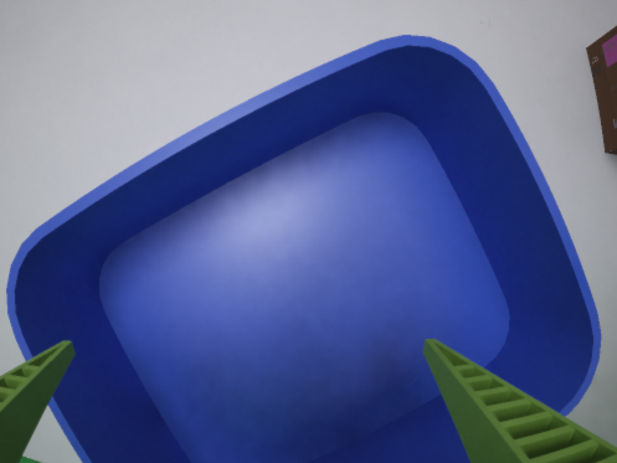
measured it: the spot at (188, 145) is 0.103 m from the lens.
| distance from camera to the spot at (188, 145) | 0.103 m |
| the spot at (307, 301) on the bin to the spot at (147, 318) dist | 0.069 m |
